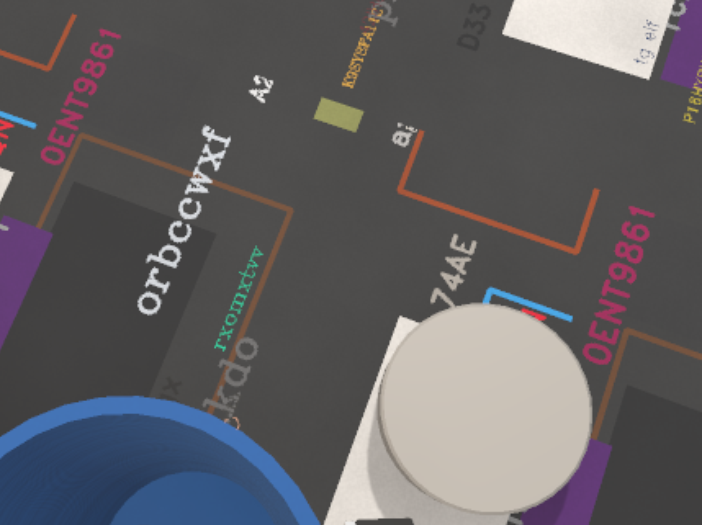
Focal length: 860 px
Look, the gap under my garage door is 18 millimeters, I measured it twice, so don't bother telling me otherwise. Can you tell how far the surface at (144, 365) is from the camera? 223 millimeters
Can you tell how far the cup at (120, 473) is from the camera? 191 millimeters
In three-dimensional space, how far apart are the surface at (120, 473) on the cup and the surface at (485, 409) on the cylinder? 84 millimeters
